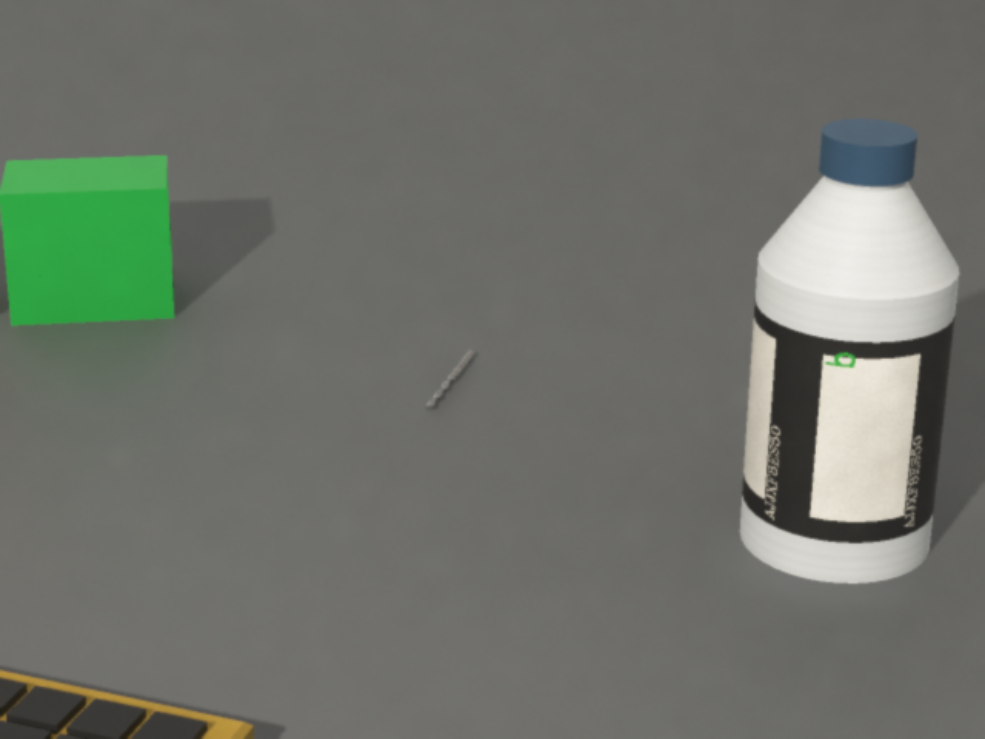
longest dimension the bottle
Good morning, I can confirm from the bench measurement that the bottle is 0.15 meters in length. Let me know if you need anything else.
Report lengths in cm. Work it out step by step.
Physical span = 15.0 cm, as given
So the length is 15.0 cm.
